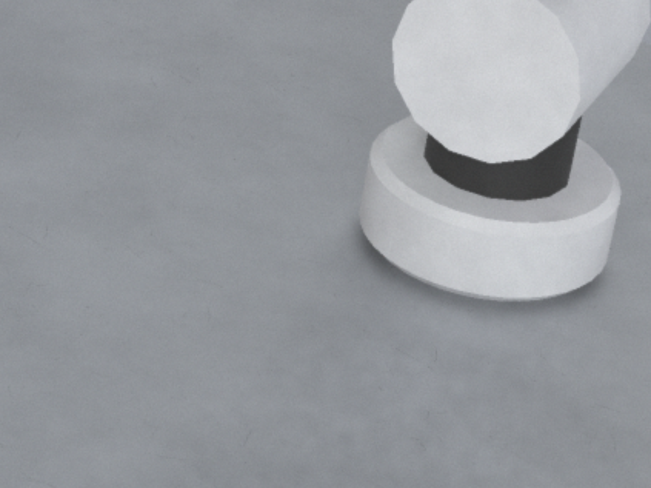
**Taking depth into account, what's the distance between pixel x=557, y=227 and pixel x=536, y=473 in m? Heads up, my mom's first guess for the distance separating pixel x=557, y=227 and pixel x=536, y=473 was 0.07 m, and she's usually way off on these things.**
0.13 m

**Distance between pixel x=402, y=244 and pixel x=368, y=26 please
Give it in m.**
roughly 0.21 m

